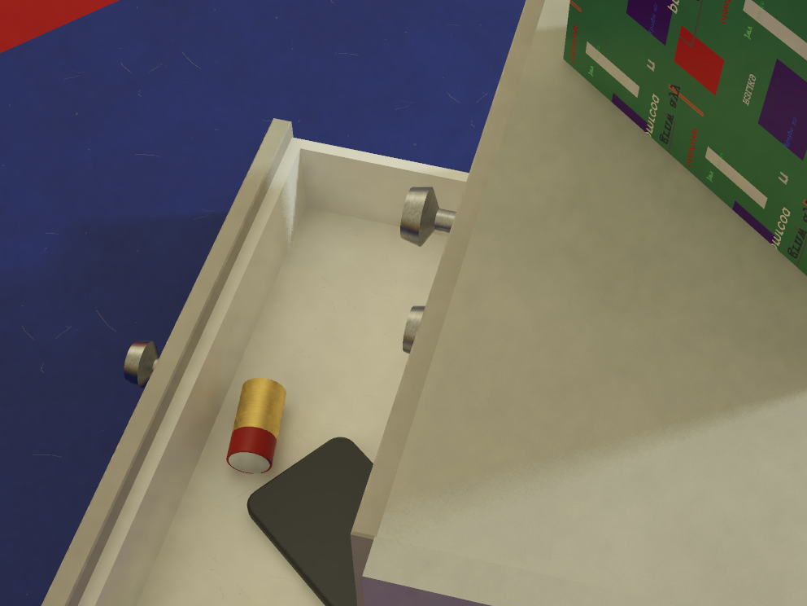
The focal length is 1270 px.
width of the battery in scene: 0.025m.
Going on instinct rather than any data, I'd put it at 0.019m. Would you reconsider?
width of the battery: 0.025m.
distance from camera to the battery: 0.723m.
